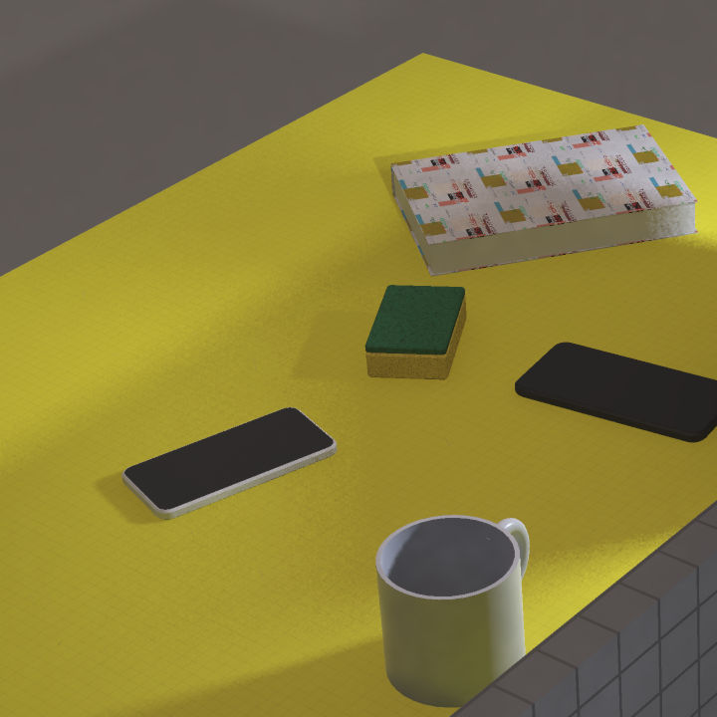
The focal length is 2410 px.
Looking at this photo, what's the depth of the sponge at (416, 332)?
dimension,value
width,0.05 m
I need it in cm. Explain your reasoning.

True span = 5.0 cm (from the question)
Endpoints: (371, 330), (461, 333)
Span in the image = √((461 − 371)² + (333 − 330)²) = 90 px
Depth = focal length × true span / span in the image = 2410 × 5.0 / 90 = 133.9 cm
